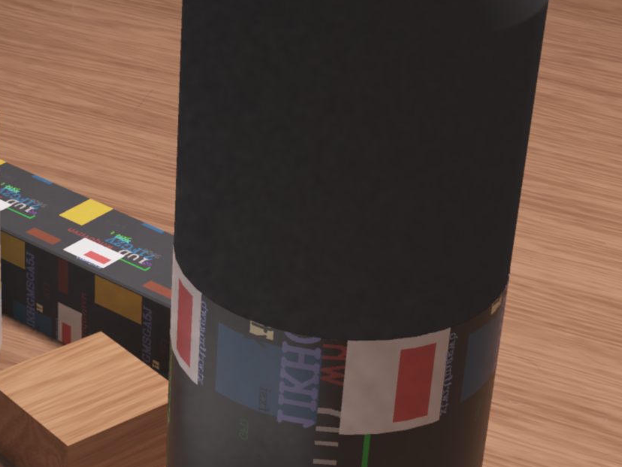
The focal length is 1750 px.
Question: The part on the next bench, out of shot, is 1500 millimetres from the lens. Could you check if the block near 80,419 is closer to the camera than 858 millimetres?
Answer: yep

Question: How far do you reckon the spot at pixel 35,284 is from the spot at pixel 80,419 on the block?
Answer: approximately 102 millimetres

